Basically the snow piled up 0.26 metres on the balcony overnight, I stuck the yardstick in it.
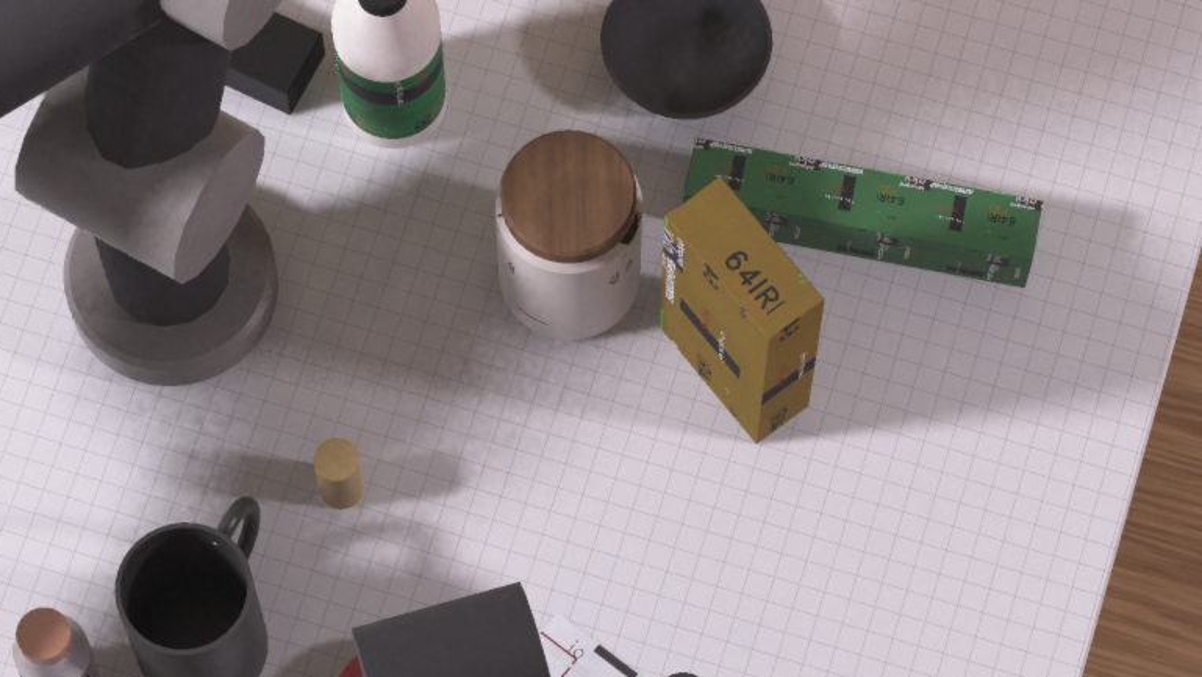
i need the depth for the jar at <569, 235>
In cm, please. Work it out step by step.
True size: about 8.1 cm
Edge pixels: (497, 234), (640, 234)
Size in pixels = 640 - 497 = 143 px
Focal length: about 4050 px
Distance = focal length * true size / size in pixels = 4050 * 8.1 / 143 = 229.4 cm
